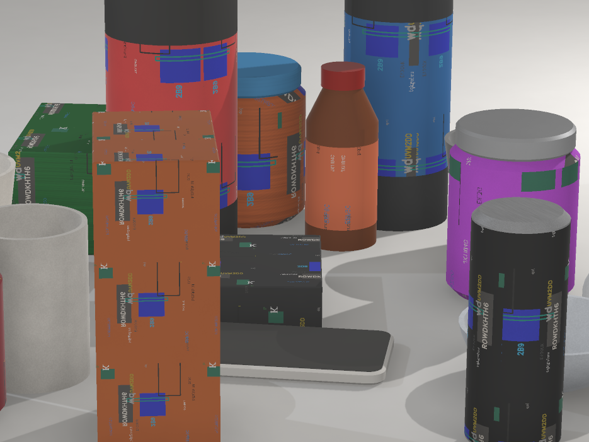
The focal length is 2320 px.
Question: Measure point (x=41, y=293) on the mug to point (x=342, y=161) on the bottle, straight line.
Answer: 12.4in

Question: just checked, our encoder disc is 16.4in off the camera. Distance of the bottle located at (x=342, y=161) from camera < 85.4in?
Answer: yes

